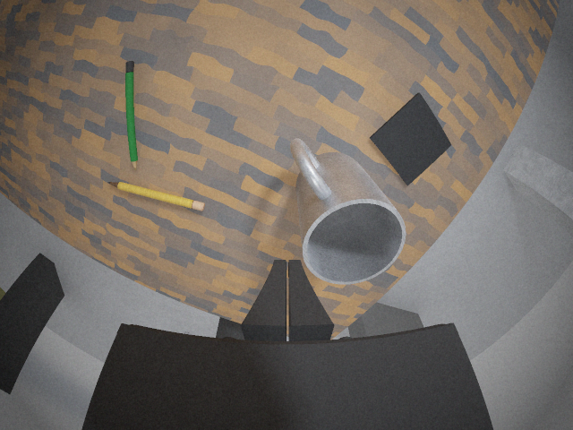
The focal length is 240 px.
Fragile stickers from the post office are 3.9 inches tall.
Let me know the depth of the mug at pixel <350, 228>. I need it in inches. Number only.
9.1
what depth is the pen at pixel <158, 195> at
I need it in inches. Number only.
9.3
